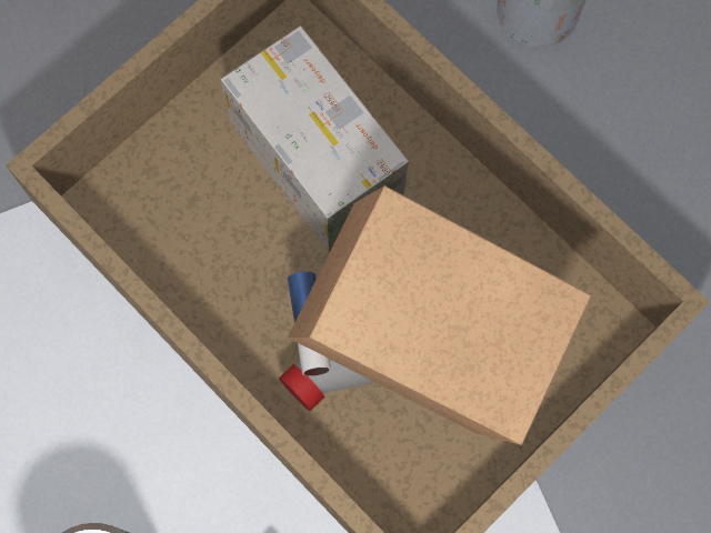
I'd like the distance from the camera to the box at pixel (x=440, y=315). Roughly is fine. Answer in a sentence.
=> The z-distance from the camera to the box at pixel (x=440, y=315) is 71 centimetres.
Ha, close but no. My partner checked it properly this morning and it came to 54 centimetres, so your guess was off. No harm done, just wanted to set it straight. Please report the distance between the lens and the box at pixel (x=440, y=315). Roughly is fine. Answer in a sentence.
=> The distance between the lens and the box at pixel (x=440, y=315) is 54 centimetres.
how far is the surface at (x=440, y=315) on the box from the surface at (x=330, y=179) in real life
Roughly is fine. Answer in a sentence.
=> Between the surface at (x=440, y=315) on the box and the surface at (x=330, y=179), the distance is 11 centimetres.
